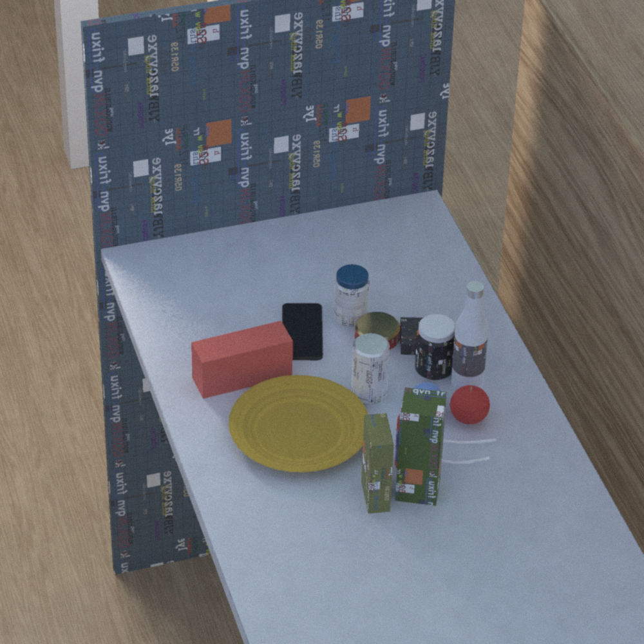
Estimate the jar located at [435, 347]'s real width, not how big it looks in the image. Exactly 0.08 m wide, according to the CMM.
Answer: 0.08 m
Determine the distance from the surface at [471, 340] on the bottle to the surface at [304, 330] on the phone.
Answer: 0.43 m
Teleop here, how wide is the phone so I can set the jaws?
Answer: 0.08 m
